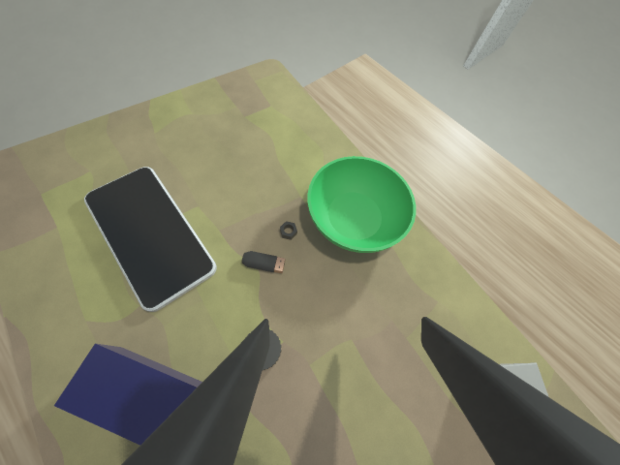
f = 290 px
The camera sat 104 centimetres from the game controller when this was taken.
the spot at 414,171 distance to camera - 36 centimetres
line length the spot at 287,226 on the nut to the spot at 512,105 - 176 centimetres
